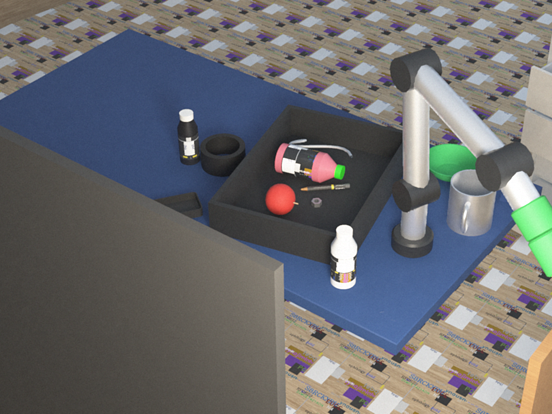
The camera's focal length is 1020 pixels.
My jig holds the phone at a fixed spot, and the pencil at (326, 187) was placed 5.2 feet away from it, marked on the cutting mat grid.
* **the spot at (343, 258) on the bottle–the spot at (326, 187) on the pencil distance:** 0.8 feet
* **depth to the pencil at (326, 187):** 5.2 feet
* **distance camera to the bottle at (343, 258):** 4.5 feet
